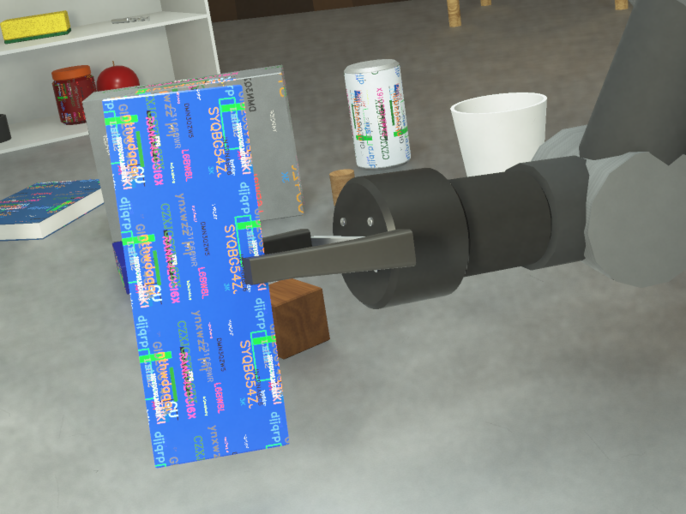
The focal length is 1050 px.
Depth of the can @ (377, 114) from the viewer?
approximately 1.223 metres
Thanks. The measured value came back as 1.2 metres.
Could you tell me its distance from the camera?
1.2 metres
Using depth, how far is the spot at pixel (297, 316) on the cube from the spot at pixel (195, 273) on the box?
approximately 0.239 metres
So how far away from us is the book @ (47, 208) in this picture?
approximately 1.192 metres
